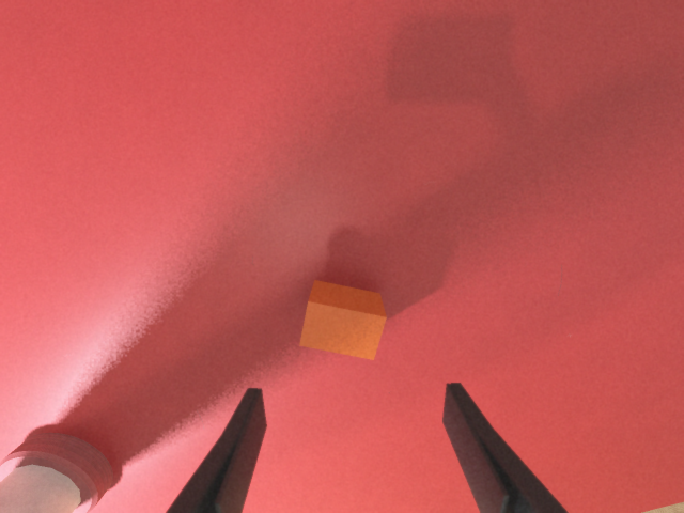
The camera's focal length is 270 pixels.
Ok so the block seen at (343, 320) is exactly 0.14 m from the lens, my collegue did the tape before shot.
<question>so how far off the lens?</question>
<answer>0.14 m.</answer>
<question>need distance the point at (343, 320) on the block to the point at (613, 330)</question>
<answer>Approx. 0.179 m.</answer>
